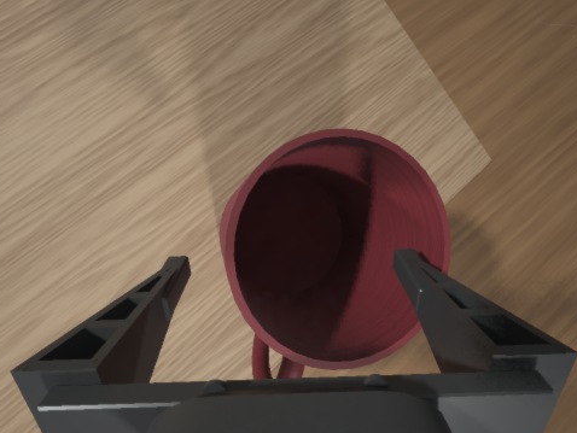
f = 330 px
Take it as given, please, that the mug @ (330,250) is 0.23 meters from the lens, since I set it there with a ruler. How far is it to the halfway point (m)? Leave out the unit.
0.115
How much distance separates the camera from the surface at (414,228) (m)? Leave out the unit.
0.147
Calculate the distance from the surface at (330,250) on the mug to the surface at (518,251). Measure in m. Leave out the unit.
0.17
